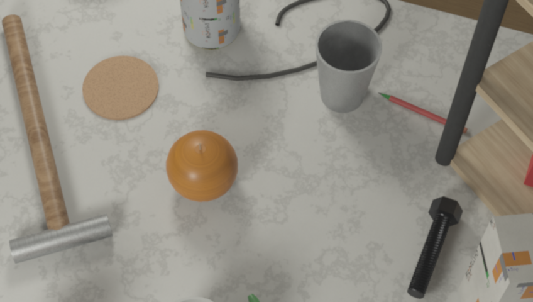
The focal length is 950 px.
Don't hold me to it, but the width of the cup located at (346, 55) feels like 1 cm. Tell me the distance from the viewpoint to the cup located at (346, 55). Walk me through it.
Real span ≈ 6.7 cm
Edge pixels: (317, 66), (376, 66)
Apparent span = 376 - 317 = 59 px
Depth = focal length × real span / apparent span = 950 × 6.7 / 59 = 107.9 cm
